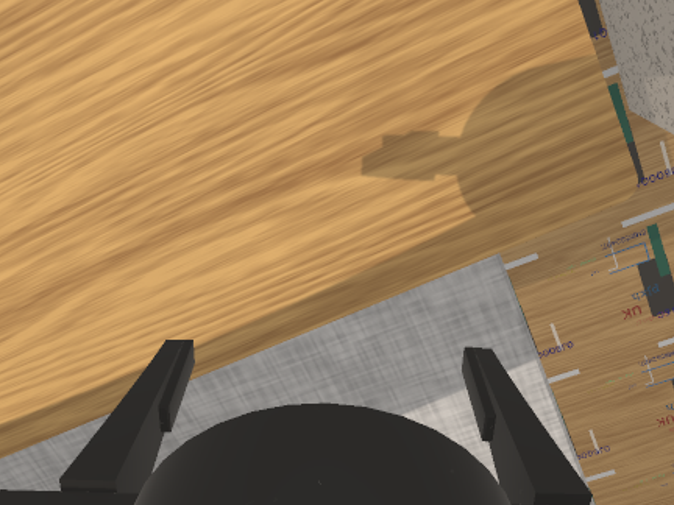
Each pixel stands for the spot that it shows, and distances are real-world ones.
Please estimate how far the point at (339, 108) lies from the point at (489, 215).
82 millimetres
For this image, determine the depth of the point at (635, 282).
1219 millimetres
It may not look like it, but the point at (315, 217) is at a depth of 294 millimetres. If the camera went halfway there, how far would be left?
147 millimetres
